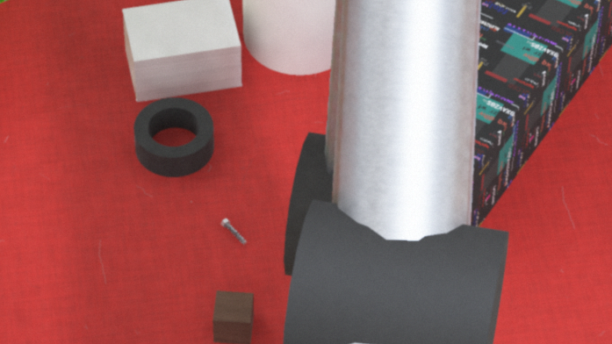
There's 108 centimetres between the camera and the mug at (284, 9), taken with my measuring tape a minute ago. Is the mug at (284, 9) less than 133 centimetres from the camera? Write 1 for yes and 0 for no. 1
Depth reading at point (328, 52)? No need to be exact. It's 111 centimetres away.
